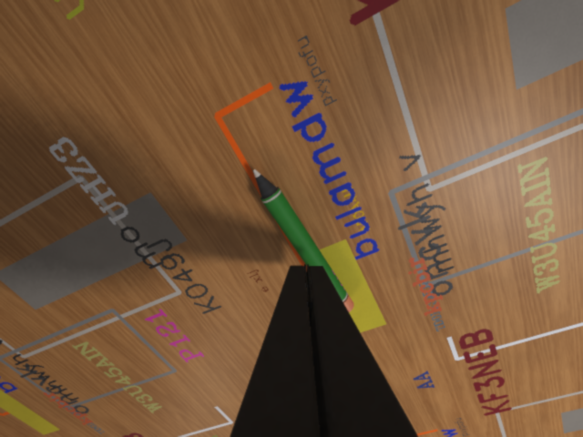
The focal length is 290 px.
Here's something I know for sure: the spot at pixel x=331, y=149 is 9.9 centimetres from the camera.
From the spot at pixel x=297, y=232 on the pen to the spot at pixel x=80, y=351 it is 13.3 centimetres.
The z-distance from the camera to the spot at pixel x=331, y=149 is 9.9 centimetres.
